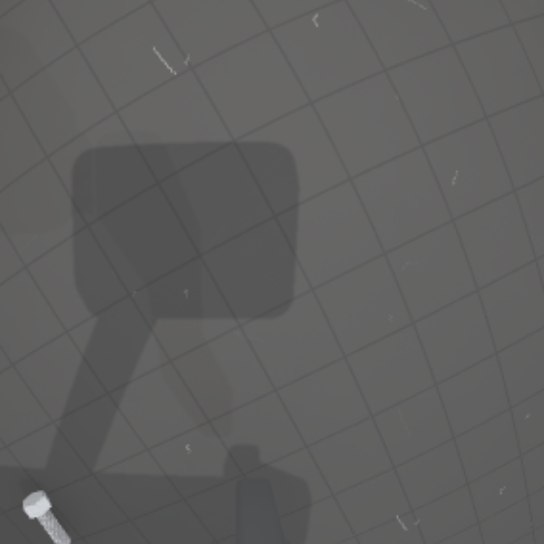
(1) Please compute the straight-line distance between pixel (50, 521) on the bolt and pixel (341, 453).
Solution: Roughly 0.11 m
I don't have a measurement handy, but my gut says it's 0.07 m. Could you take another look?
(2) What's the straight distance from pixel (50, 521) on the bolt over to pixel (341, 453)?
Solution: Roughly 0.11 m
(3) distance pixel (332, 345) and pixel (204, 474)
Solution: Roughly 0.06 m
